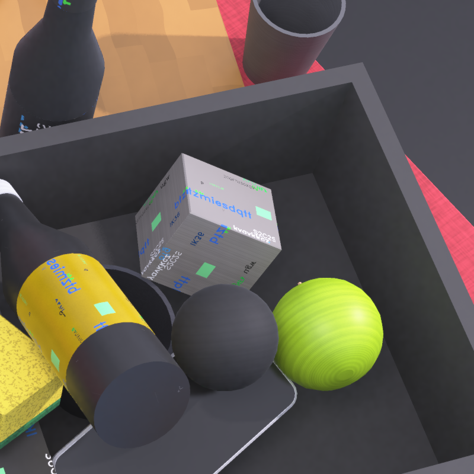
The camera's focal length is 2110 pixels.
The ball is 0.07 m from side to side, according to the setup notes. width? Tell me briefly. You said it's 0.07 m.
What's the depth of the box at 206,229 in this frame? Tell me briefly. 1.43 m.
